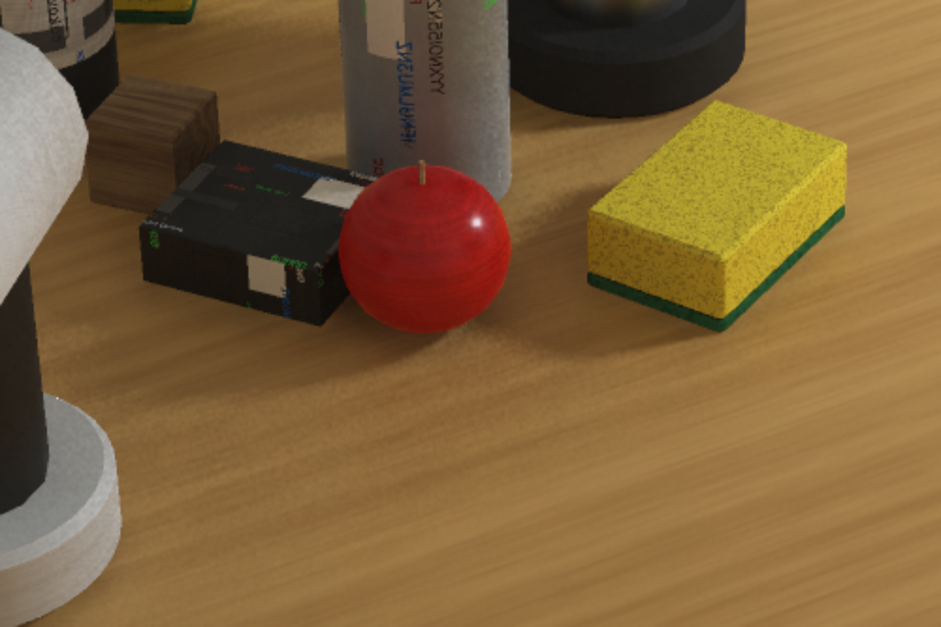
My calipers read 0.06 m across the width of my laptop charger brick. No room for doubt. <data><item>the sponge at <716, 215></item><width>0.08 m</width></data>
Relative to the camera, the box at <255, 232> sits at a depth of 1.62 m.
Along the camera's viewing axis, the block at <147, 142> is 1.66 m out.
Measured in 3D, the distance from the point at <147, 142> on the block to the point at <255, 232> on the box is 0.08 m.
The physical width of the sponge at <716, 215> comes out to 0.08 m.
